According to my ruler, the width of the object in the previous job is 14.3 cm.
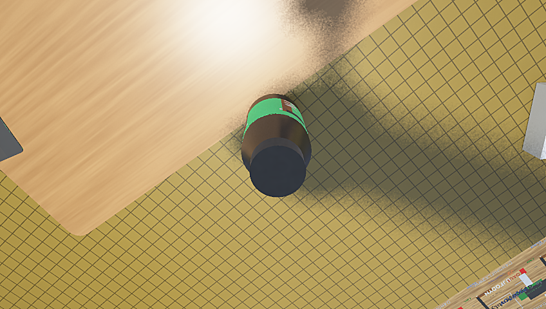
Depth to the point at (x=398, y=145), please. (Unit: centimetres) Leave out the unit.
29.2
